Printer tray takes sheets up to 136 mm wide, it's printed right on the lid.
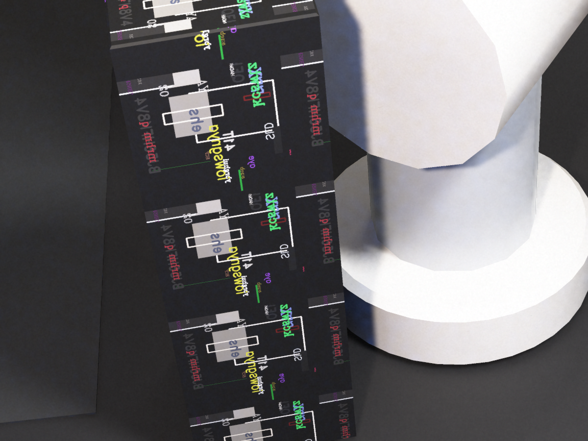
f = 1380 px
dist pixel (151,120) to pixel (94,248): 238 mm
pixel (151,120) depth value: 461 mm
